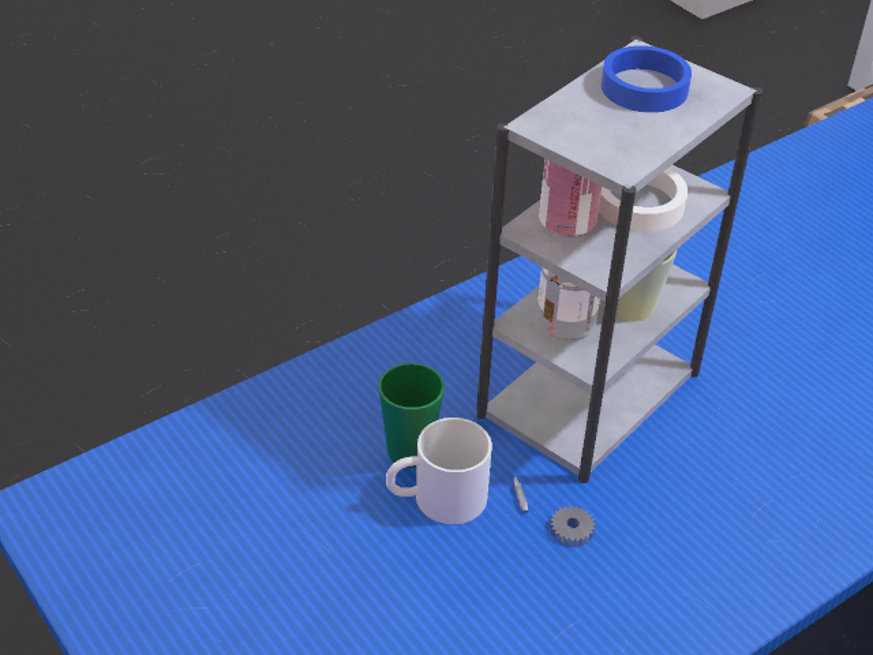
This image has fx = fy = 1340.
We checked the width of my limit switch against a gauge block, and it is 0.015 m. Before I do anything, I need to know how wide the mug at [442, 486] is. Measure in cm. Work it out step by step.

Distance from the camera: about 148.9 cm
Endpoints: (417, 447), (487, 493)
Size in the image = sqrt((487 - 417)^2 + (493 - 447)^2) = 84 px
Physical size = distance from the camera * size in the image / focal length = 148.9 * 84 / 1340 = 9.3 cm
